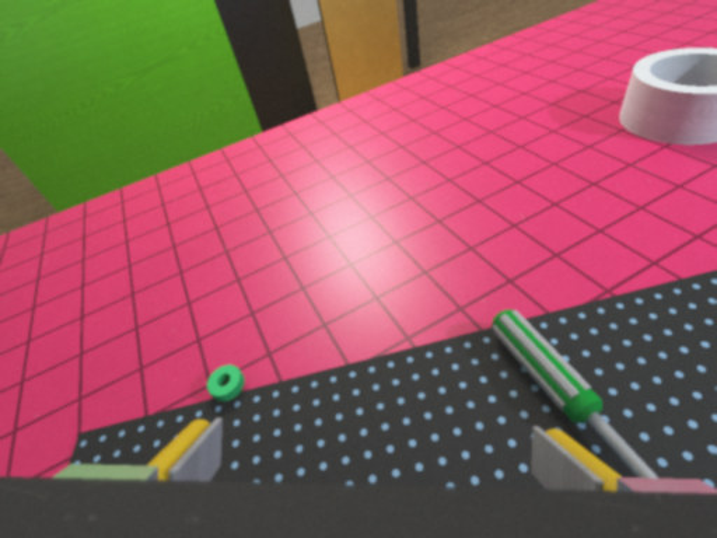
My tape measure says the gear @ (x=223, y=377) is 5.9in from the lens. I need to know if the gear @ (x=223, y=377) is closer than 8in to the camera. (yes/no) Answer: yes
